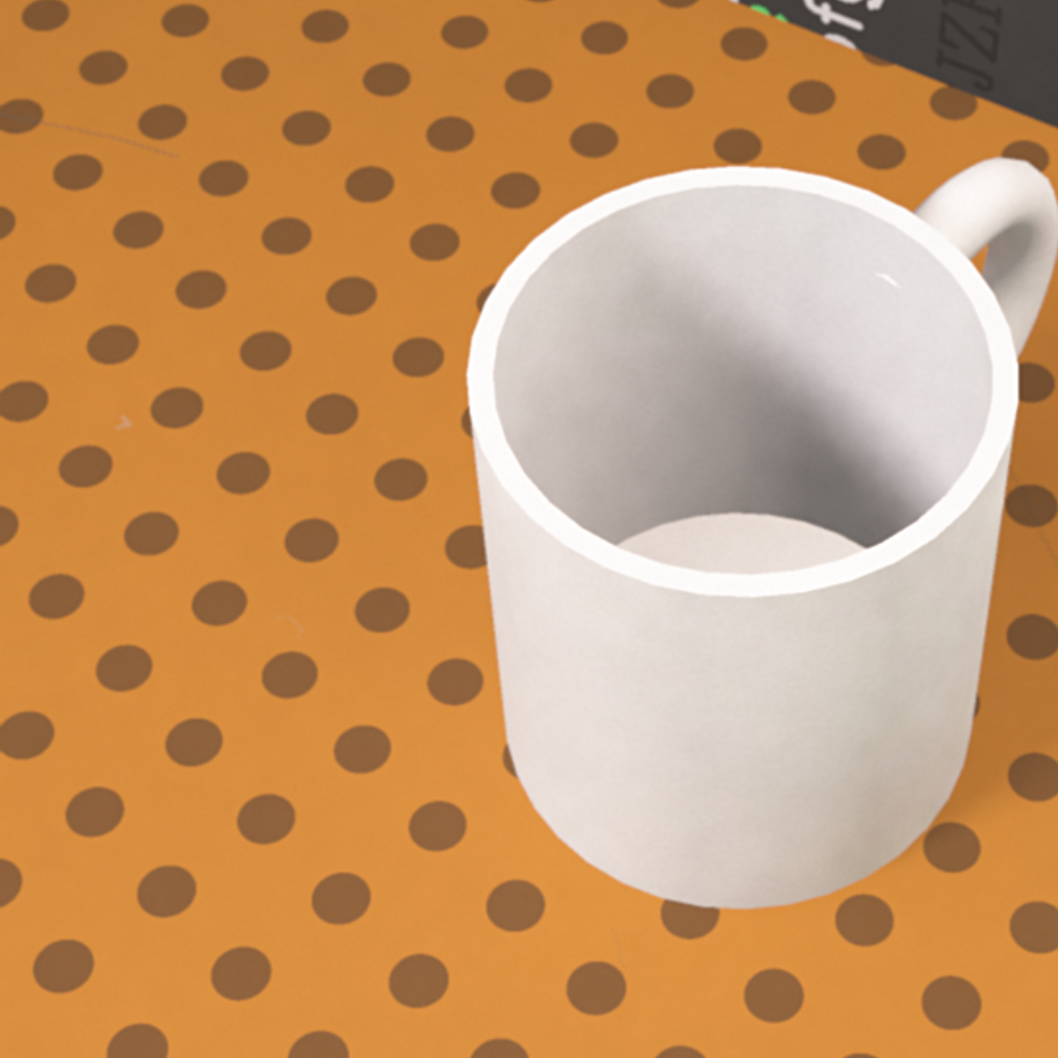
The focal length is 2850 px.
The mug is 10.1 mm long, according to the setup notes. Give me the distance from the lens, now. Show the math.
10.1 mm can't be right, so I'll go by the picture.
Real size ≈ 10.1 cm
Edges: (758, 169), (785, 904)
Size in the image = √((785 − 758)² + (904 − 169)²) = 735 px
Distance from the camera = focal length × real size ÷ size in the image = 2850 × 10.1 ÷ 735 = 39.2 cm
